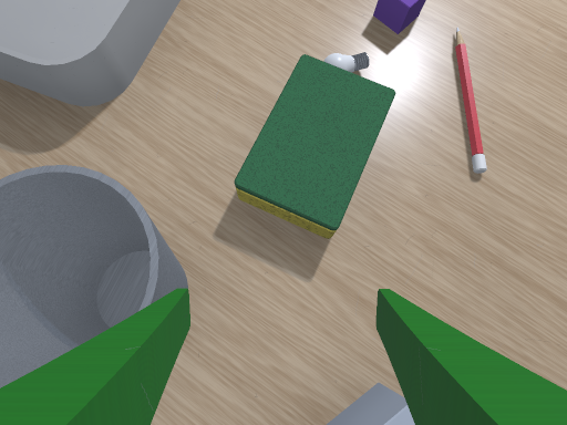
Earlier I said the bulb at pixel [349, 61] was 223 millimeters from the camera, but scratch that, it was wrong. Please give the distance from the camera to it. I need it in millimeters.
266 millimeters
